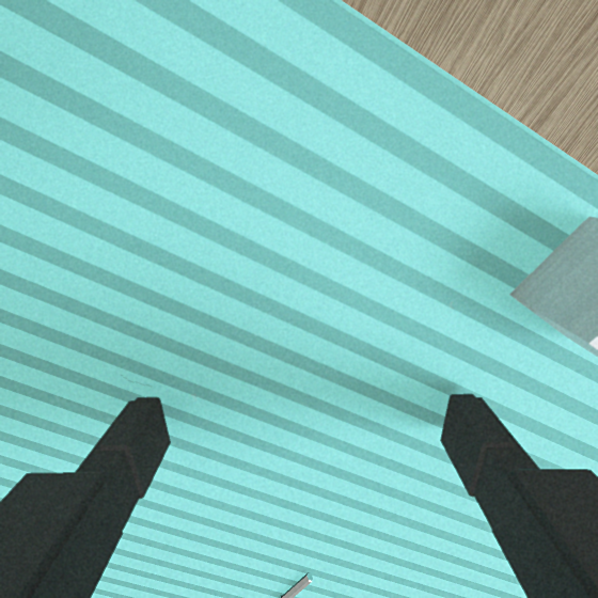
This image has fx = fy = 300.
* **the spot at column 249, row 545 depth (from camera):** 6.3 inches
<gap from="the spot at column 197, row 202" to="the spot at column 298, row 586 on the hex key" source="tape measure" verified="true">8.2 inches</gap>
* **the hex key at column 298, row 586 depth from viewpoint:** 6.7 inches
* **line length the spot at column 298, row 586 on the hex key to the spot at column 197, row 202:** 8.2 inches
